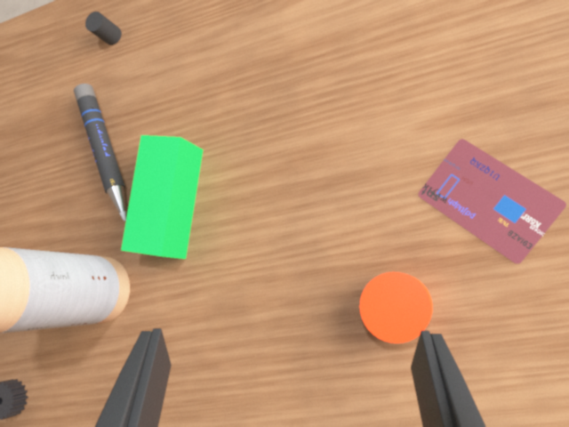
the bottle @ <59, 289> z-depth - 14.2 inches
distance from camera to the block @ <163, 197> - 15.6 inches
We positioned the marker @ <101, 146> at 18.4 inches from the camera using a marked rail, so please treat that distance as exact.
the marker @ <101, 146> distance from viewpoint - 18.4 inches
